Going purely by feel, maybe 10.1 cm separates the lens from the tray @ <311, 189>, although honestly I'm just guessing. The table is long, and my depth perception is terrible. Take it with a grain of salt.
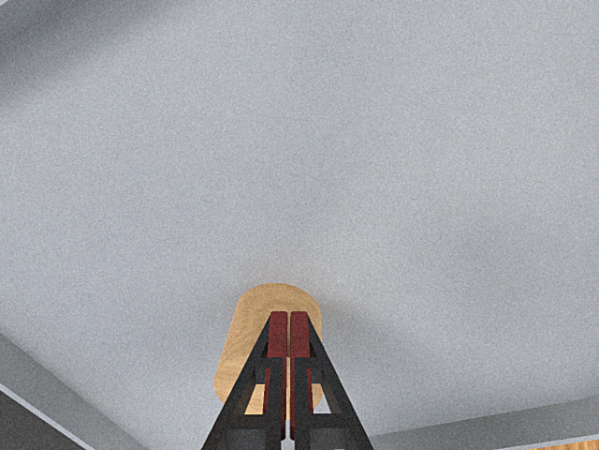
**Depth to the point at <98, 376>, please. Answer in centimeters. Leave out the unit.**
17.4

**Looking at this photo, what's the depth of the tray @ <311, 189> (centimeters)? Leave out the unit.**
11.2

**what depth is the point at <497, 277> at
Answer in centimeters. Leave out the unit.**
12.8

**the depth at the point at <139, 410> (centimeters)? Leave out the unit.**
18.9

